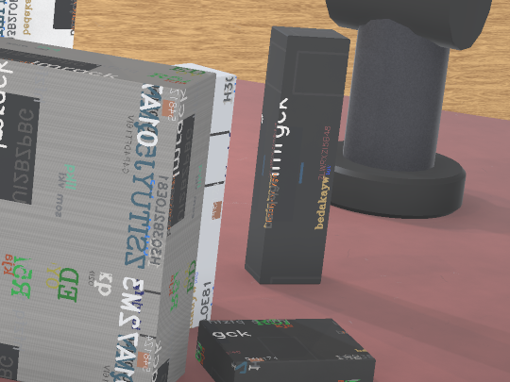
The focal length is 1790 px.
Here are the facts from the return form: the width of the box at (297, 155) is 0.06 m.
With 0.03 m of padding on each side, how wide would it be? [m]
0.12 m.

